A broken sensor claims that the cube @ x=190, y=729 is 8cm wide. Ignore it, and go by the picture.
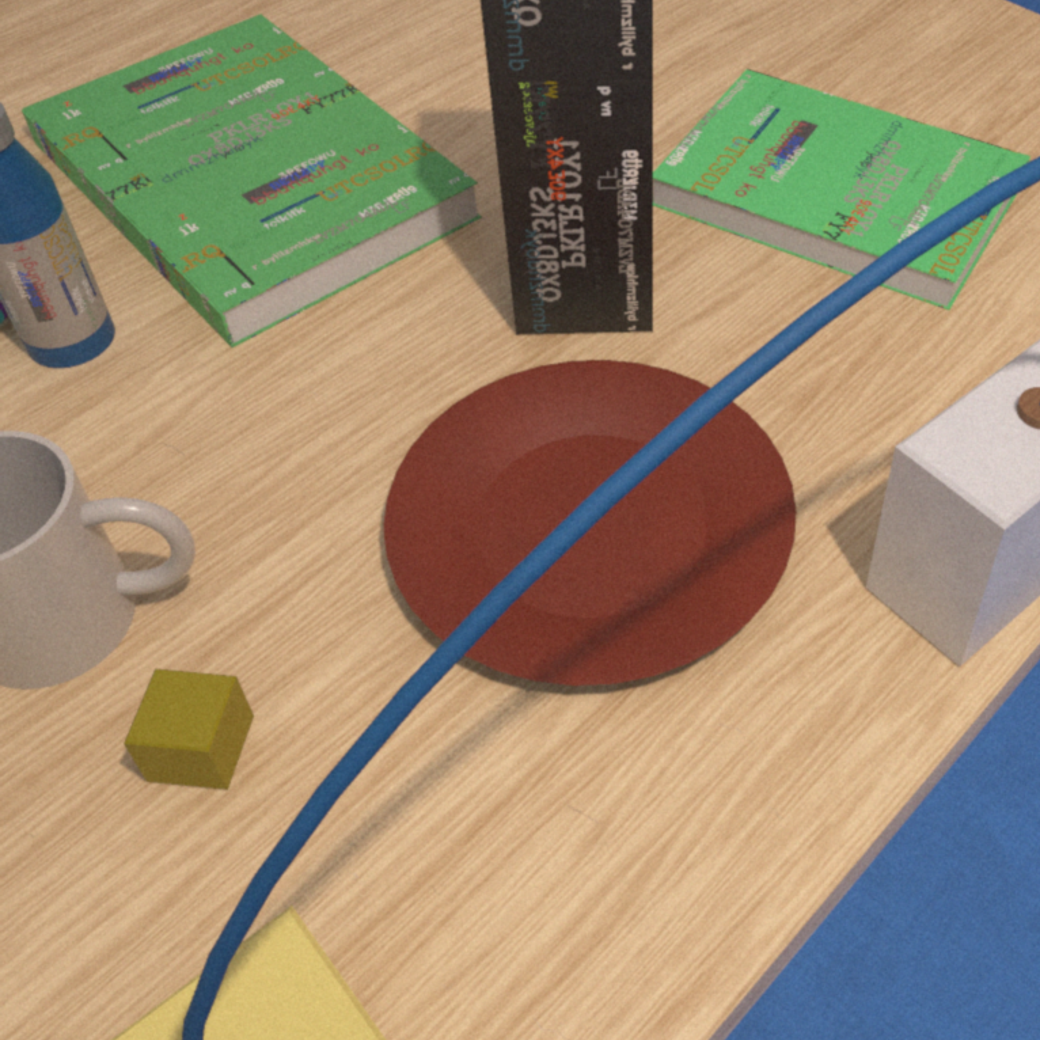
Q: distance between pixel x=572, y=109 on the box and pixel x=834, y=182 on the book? 21cm.
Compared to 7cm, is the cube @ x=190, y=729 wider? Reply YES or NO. NO.
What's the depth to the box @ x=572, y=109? 60cm.
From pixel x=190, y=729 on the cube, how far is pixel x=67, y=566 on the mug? 8cm.
